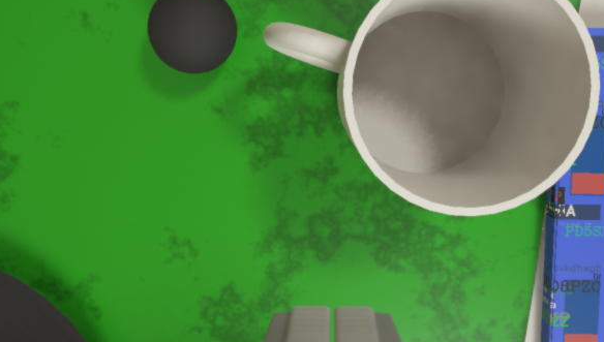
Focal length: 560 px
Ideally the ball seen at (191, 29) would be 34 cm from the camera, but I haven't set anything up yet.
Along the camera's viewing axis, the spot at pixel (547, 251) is 29.5 cm out.
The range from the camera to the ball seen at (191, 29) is 25.2 cm.
